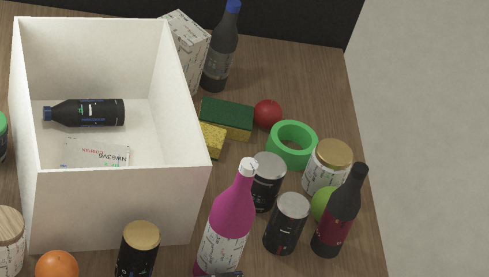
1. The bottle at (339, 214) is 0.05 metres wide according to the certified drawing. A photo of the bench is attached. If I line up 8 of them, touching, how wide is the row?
0.4 metres
